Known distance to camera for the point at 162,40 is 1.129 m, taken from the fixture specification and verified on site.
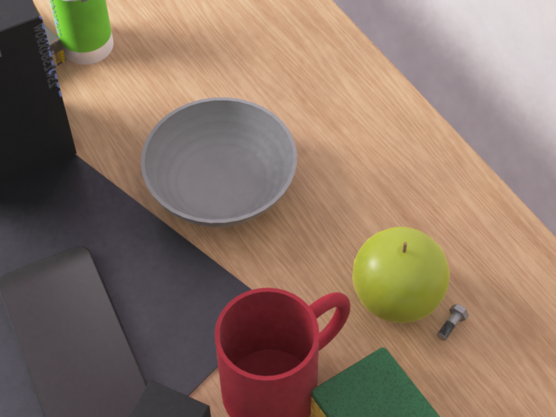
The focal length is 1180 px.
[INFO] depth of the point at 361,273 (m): 0.918
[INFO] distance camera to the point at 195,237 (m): 1.002
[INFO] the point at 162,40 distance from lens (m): 1.129
